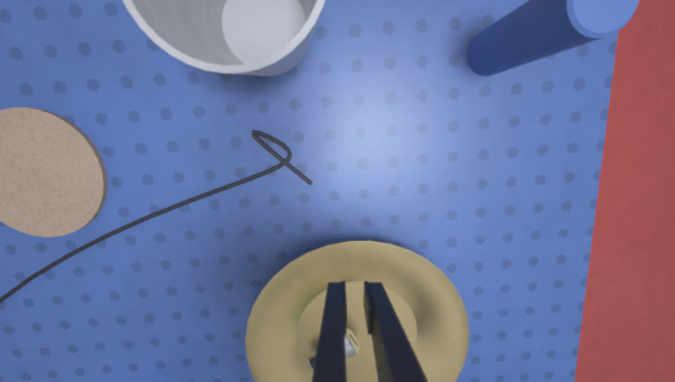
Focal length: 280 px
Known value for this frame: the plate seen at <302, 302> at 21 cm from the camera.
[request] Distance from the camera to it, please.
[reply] Using the given value, 21 cm.
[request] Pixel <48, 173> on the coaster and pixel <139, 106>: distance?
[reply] It comes to 7.6 cm.
